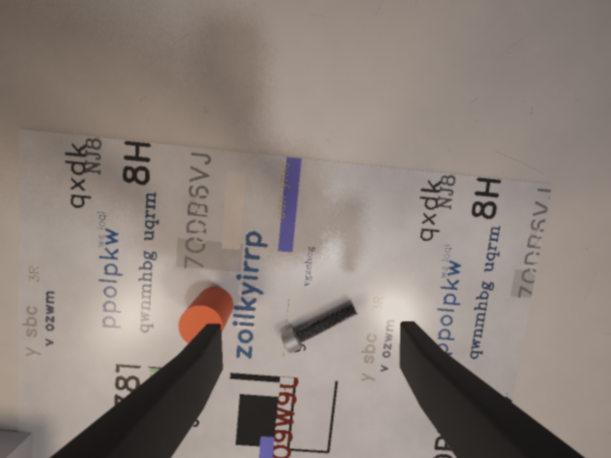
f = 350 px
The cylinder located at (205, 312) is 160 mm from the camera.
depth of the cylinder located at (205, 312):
160 mm
